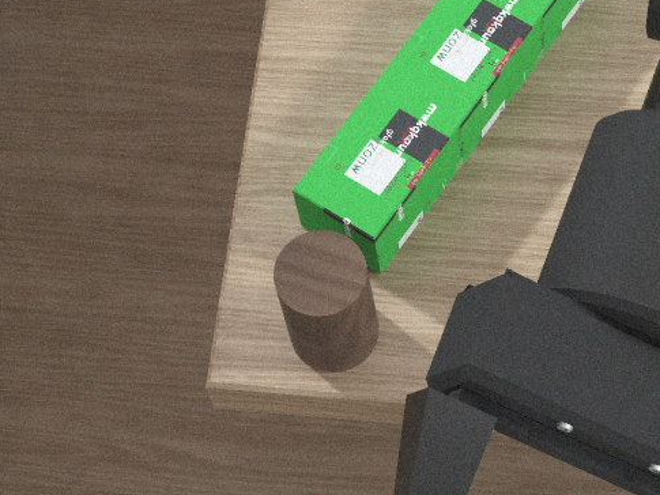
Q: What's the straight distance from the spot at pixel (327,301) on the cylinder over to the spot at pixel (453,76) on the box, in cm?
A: 13 cm
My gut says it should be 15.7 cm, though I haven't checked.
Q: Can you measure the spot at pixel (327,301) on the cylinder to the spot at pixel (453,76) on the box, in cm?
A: 13 cm
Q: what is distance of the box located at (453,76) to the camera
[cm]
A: 115.5 cm
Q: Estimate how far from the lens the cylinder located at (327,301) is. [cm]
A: 108.9 cm
